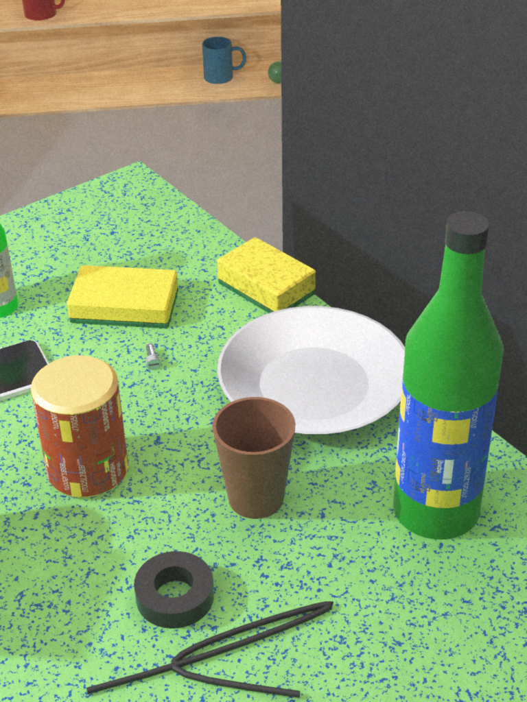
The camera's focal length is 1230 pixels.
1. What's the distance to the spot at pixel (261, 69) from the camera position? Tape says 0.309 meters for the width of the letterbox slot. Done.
It's 3.264 meters away.
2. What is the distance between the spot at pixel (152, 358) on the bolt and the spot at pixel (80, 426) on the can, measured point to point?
Roughly 0.195 meters in a straight line.
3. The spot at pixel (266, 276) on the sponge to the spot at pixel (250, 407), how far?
Roughly 0.257 meters in a straight line.
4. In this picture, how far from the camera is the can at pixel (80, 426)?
Looks like 1.033 meters.
